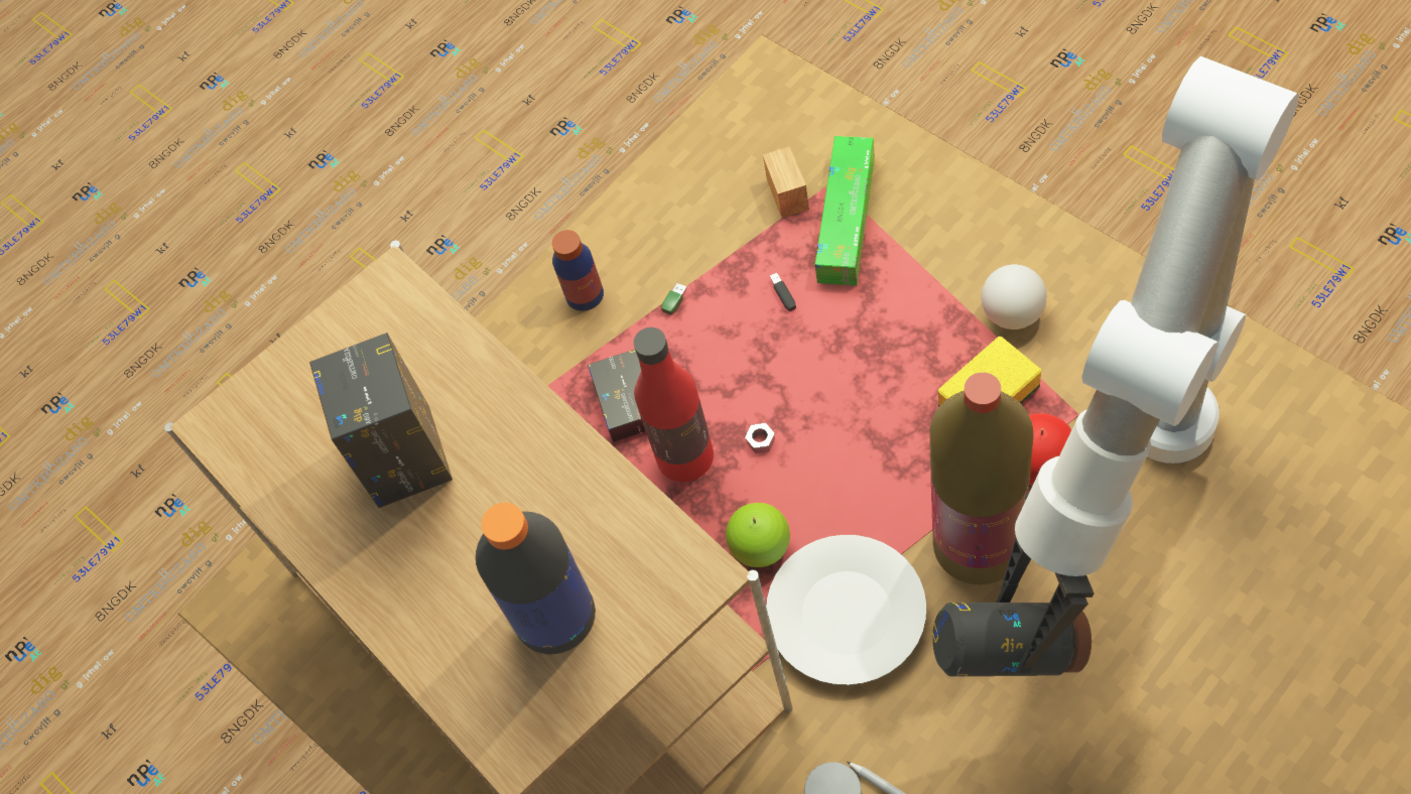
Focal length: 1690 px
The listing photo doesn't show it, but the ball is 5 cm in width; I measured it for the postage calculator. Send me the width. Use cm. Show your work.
True size = 5.0 cm, as given
There's nothing to calculate: the width is 5.0 cm.
